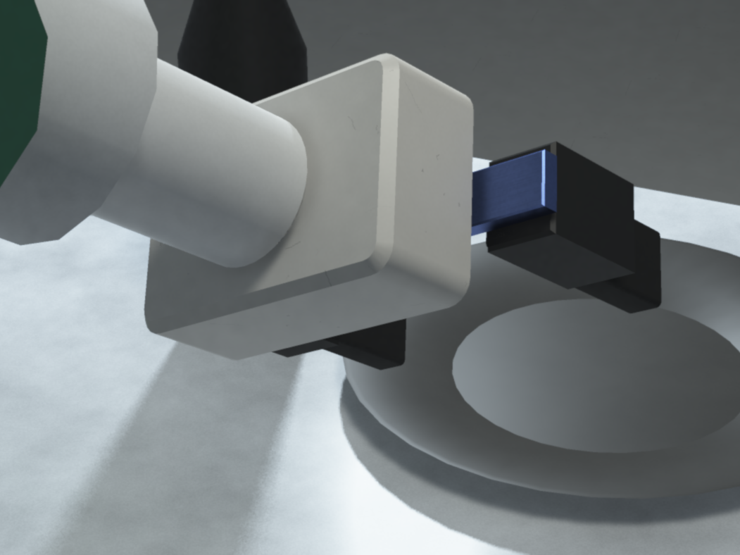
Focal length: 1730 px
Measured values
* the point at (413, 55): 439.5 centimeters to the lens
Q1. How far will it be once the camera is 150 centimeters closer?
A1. 289.5 centimeters

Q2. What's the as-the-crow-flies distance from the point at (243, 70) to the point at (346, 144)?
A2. about 48.1 centimeters

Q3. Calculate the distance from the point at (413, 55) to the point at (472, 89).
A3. about 27.7 centimeters

